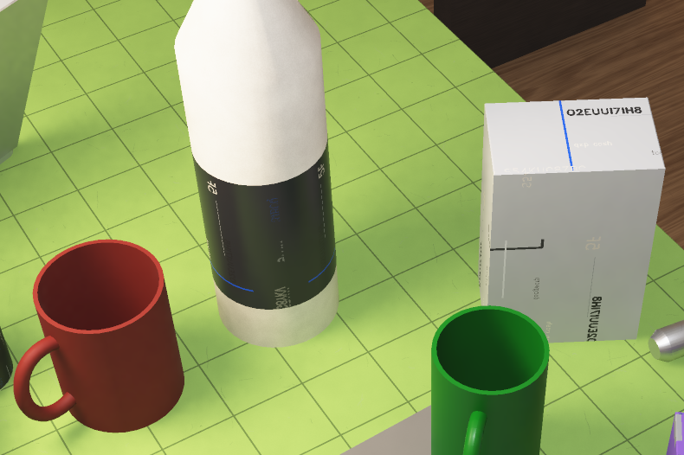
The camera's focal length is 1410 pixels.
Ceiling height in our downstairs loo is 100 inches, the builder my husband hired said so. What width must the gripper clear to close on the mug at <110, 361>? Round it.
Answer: 4 inches
